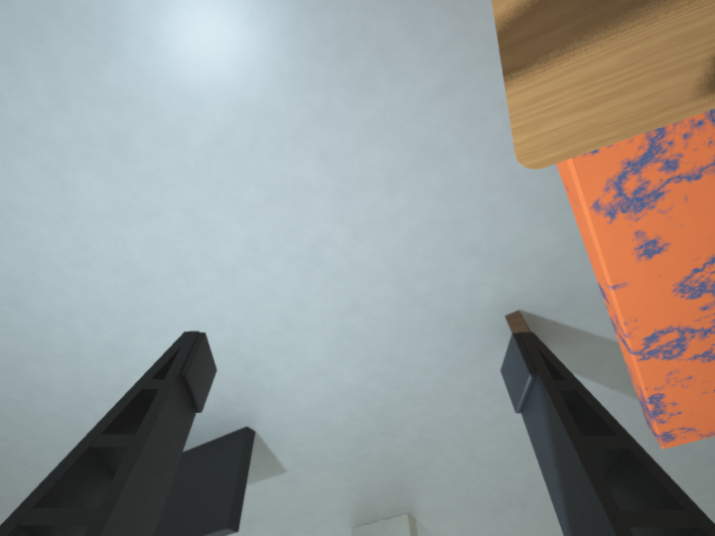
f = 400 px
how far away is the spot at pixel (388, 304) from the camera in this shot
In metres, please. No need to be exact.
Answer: Approximately 1.44 meters.
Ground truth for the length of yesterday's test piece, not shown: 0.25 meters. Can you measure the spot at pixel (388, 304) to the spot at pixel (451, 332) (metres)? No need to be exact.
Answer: Approximately 0.29 meters.
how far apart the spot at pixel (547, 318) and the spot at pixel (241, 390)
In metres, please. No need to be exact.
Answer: Approximately 1.29 meters.
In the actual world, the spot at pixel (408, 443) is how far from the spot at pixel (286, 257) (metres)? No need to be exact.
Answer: Approximately 1.35 meters.
